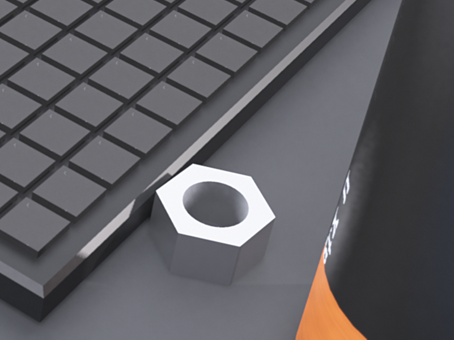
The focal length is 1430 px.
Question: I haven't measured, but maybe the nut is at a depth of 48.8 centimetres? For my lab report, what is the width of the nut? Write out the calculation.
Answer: Depth ~ 43.5 cm
Edges: (152, 211), (269, 237)
Size in the image = sqrt((269 - 152)**2 + (237 - 211)**2) = 120 px
Physical size = depth * size in the image / focal length = 43.5 * 120 / 1430 = 3.7 cm
